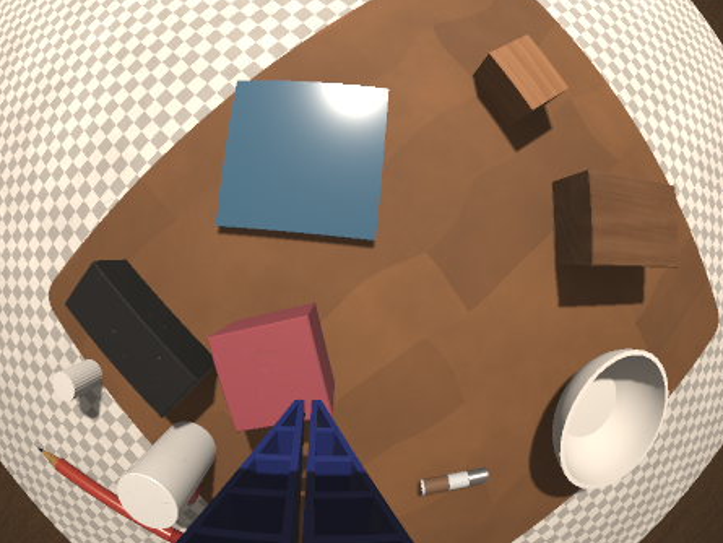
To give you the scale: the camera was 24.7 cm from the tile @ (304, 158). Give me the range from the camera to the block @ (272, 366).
~19.9 cm

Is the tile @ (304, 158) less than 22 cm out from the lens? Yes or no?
no

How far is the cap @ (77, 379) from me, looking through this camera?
~21.8 cm

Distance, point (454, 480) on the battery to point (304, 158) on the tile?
~26.7 cm

